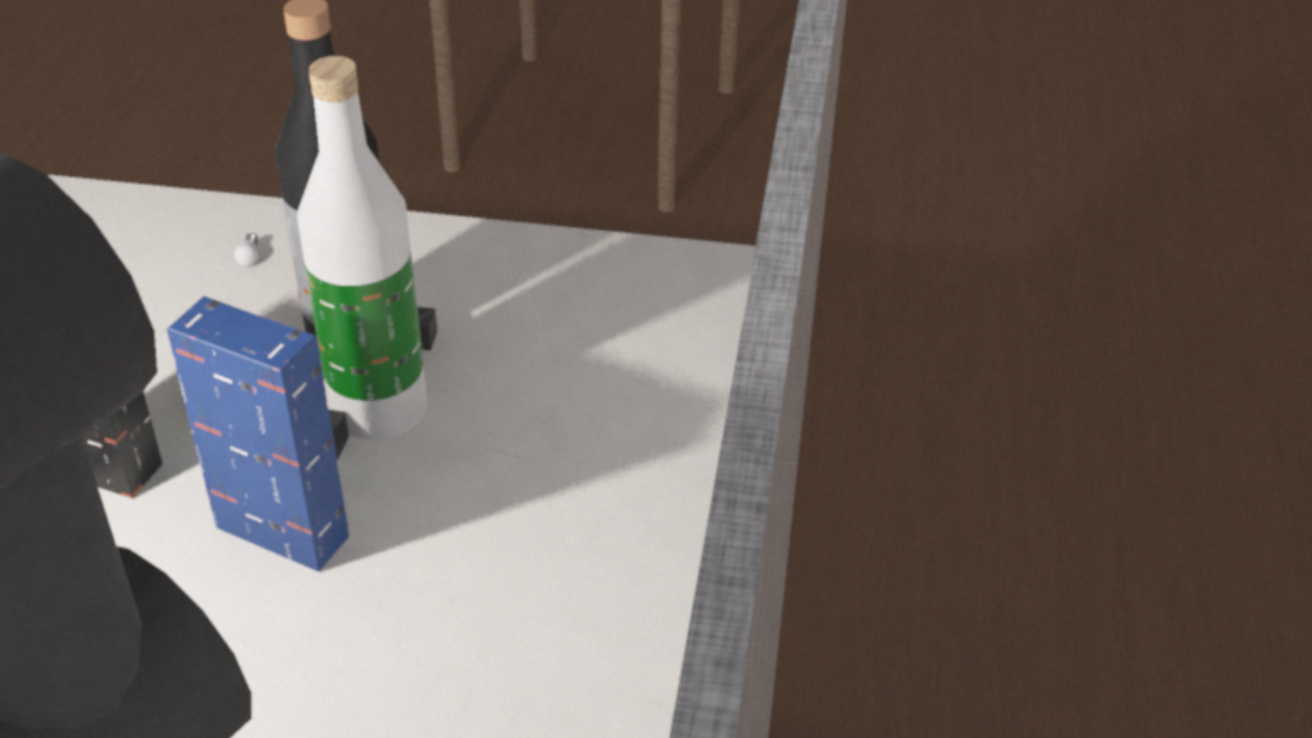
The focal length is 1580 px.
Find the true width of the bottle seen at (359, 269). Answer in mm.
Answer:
approx. 74 mm
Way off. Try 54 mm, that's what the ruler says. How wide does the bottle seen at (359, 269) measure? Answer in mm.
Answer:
54 mm
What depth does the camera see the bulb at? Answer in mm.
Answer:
approx. 992 mm
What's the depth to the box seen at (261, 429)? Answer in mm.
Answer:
approx. 753 mm
